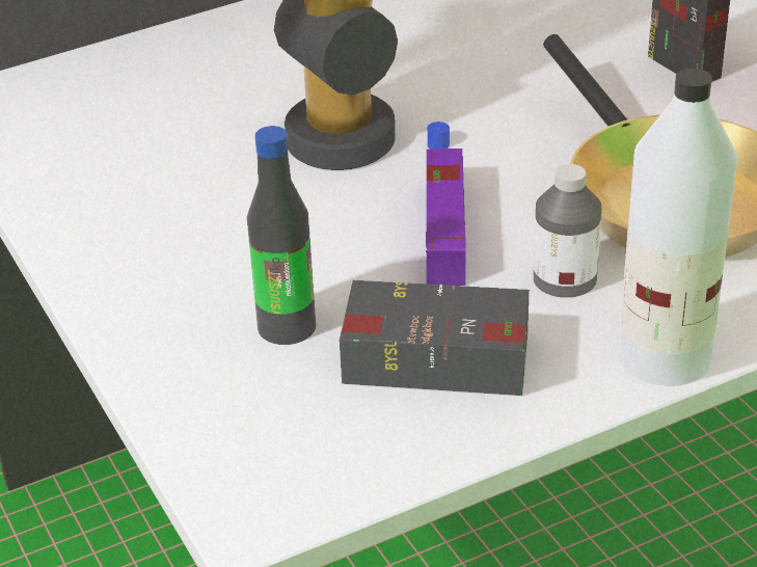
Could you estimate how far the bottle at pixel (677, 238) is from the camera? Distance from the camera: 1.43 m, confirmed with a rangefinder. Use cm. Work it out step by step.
Distance from the camera: about 143.0 cm (given)
So the depth is 143.0 cm.
